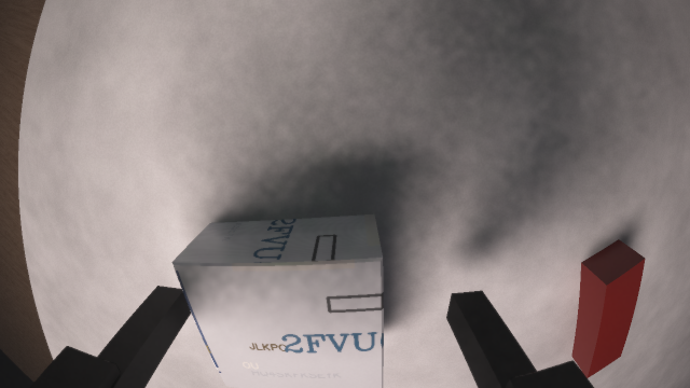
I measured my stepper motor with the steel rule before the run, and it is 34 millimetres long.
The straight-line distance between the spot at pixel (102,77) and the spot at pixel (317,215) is 124 millimetres.
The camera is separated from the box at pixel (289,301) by 96 millimetres.
